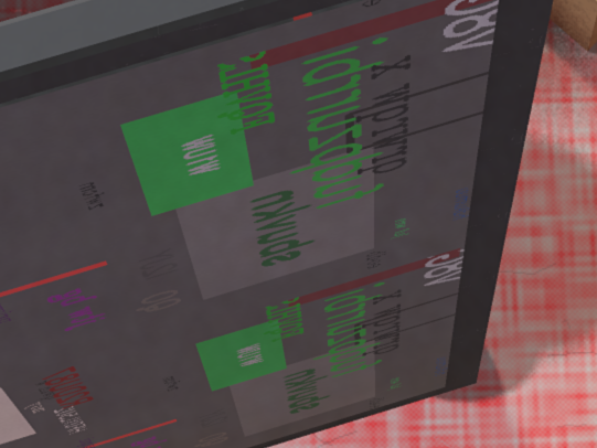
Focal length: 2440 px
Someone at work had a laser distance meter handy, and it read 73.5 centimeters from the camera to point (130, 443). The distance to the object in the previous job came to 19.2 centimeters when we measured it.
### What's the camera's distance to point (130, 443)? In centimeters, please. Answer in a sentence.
Point (130, 443) sits 73.5 centimeters from the camera.

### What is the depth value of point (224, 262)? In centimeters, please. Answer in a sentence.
The distance between the lens and point (224, 262) is 56.8 centimeters.

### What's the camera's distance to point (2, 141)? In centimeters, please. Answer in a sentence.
The camera is separated from point (2, 141) by 44.3 centimeters.

